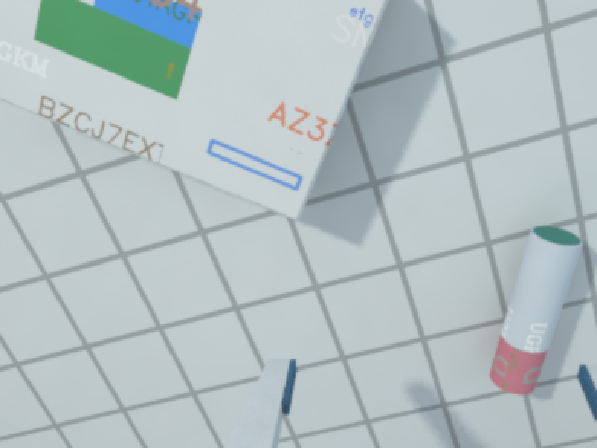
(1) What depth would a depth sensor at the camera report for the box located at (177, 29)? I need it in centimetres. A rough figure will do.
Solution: 14 centimeters
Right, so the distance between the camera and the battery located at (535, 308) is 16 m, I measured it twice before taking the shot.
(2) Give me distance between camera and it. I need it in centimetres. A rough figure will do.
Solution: I think there's been a mix-up: it looks like 16 centimeters, not 16 m.
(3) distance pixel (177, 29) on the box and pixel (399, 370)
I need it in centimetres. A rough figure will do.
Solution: 12 centimeters
